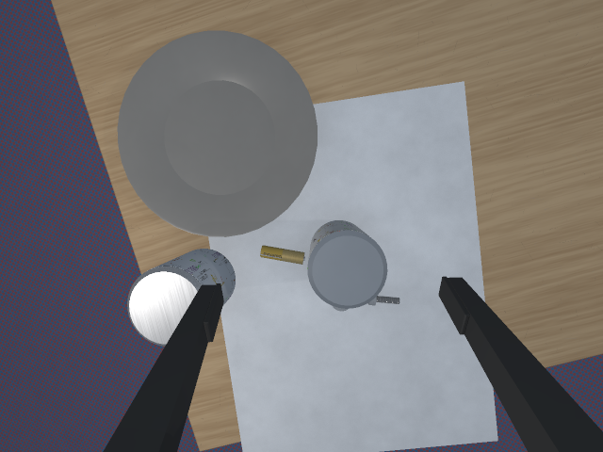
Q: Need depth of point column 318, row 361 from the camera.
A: 0.415 m
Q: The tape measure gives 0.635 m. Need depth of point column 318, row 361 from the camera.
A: 0.635 m
